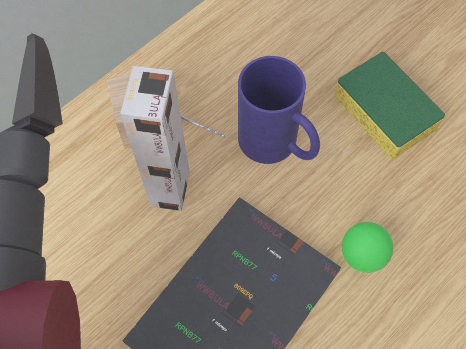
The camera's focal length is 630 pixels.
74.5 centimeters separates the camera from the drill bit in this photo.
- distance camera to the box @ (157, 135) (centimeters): 54.5
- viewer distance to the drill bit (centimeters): 74.5
